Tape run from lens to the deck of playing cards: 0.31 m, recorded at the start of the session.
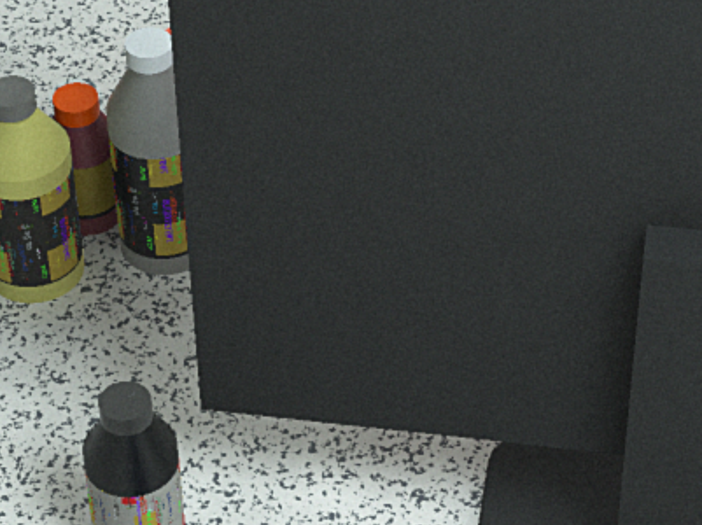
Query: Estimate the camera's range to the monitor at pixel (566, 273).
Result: Roughly 1.33 m
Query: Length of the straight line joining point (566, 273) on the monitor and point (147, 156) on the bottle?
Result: Roughly 0.37 m
